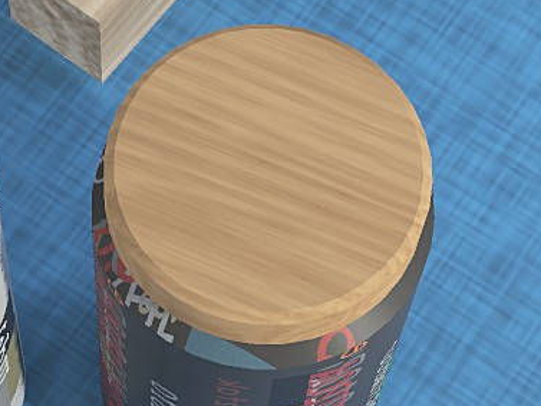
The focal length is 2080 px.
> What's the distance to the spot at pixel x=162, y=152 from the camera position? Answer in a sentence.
The depth at the spot at pixel x=162, y=152 is 39.8 centimeters.
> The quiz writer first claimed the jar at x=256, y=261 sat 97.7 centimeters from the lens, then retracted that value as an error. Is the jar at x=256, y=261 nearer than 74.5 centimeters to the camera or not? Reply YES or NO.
YES.
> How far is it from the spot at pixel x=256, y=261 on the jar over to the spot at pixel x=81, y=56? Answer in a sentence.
Measured in 3D, the distance from the spot at pixel x=256, y=261 on the jar to the spot at pixel x=81, y=56 is 17.6 centimeters.
